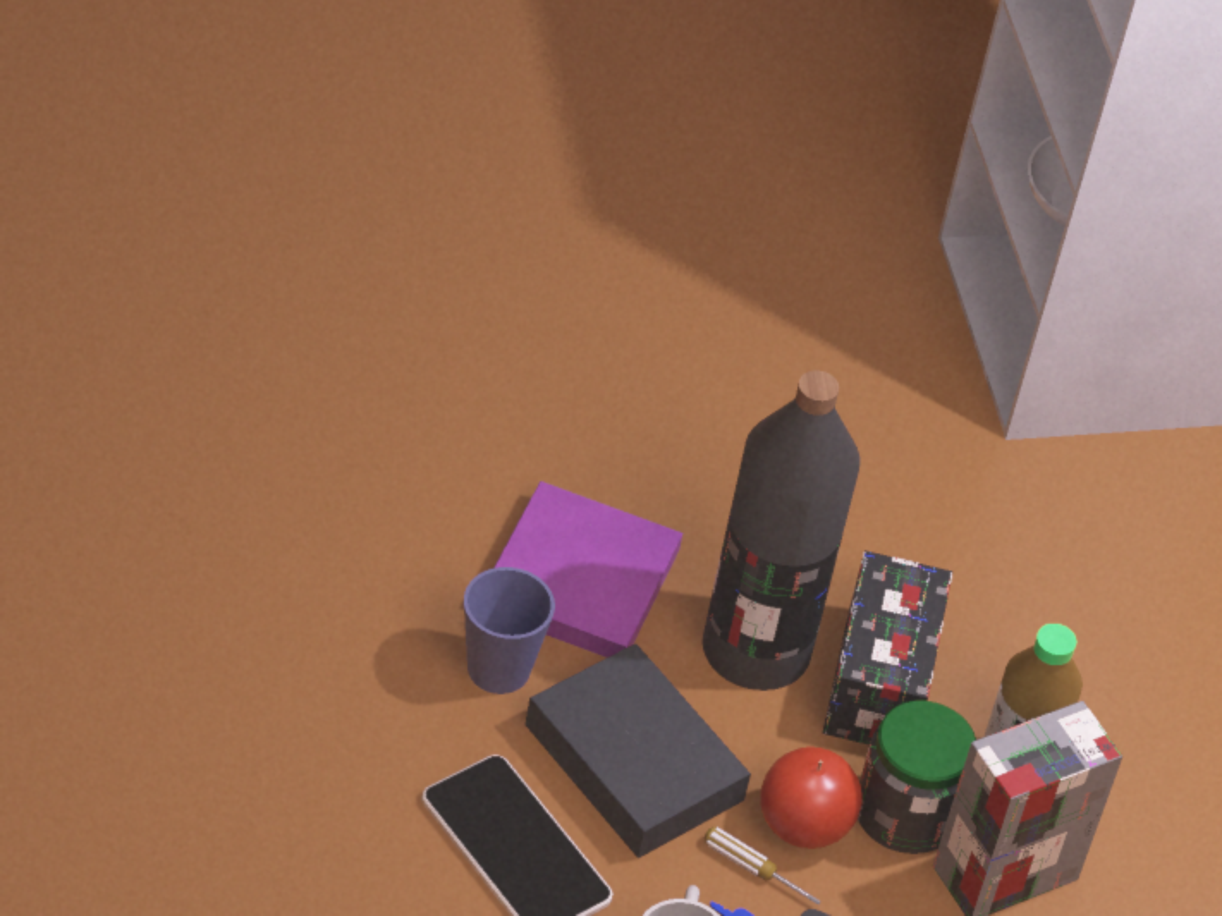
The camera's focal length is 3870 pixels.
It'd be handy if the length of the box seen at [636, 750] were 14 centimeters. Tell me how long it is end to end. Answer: 15 centimeters.
